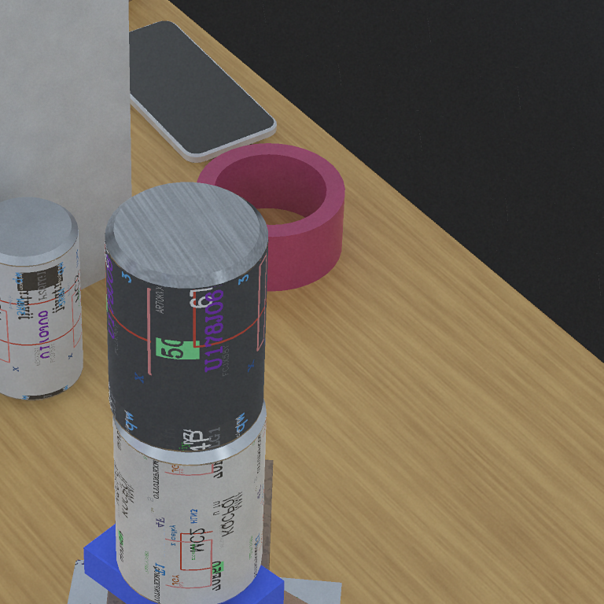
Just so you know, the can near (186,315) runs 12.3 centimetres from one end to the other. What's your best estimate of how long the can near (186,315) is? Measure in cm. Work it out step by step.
Physical span: about 12.3 cm (your figure)
No estimate is needed, so the answer is 12.3 cm.
